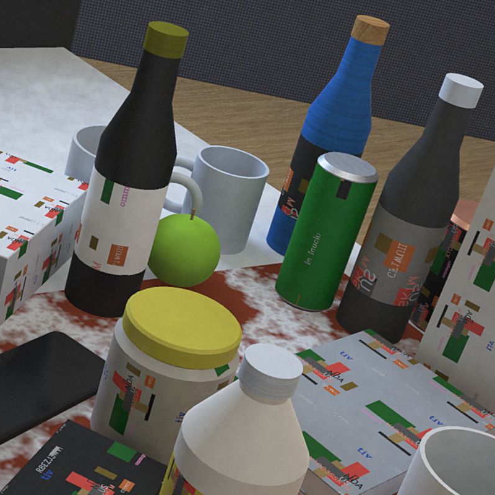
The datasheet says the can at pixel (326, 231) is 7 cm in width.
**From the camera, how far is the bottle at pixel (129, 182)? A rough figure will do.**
about 111 cm

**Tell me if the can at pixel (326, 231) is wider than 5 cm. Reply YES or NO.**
YES

